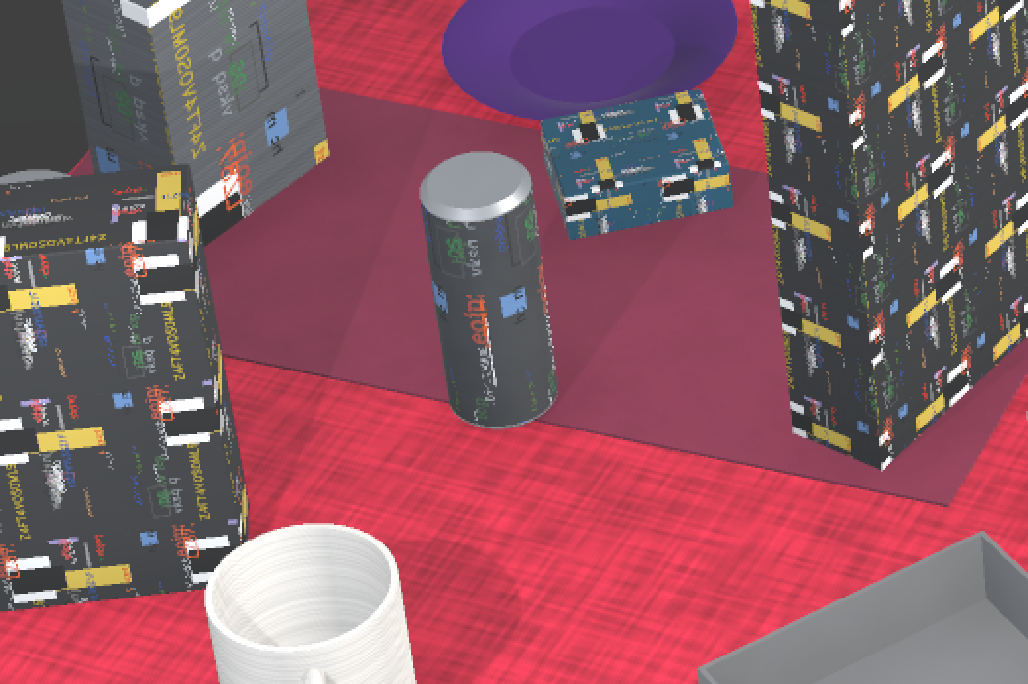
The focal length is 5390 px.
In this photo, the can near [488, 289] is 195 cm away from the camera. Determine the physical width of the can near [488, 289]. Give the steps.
Depth: about 195.0 cm, as given
Opposite edges: (436, 298), (543, 282)
Size in the image = sqrt((543 - 436)^2 + (298 - 282)^2) = 108 px
True size = depth * size in the image / focal length = 195.0 * 108 / 5390 = 3.9 cm
